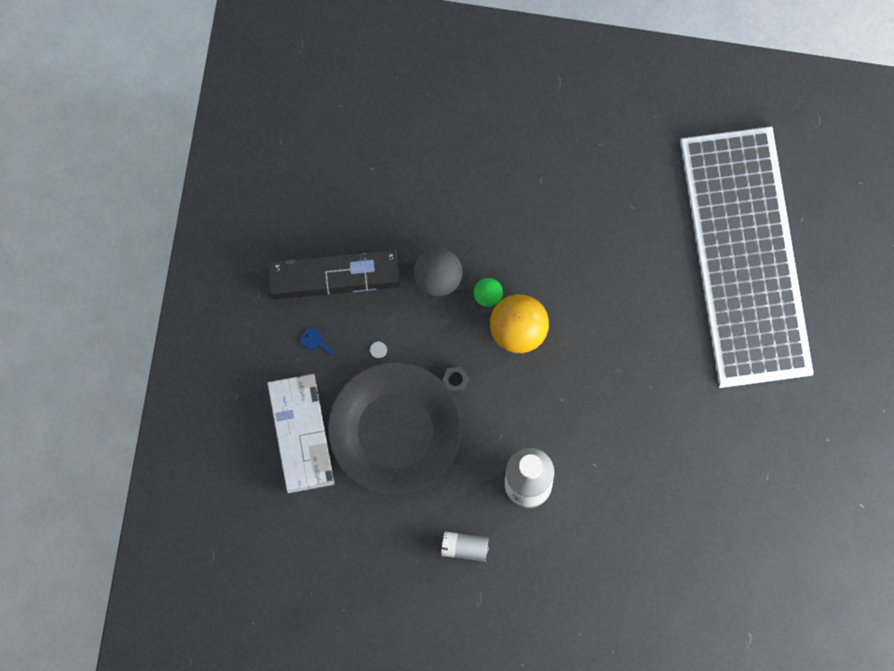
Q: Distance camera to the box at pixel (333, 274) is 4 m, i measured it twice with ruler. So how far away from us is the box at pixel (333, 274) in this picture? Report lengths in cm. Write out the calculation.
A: Distance from the camera = 400.0 cm (from the question)
There's nothing to calculate: the depth is 400.0 cm.
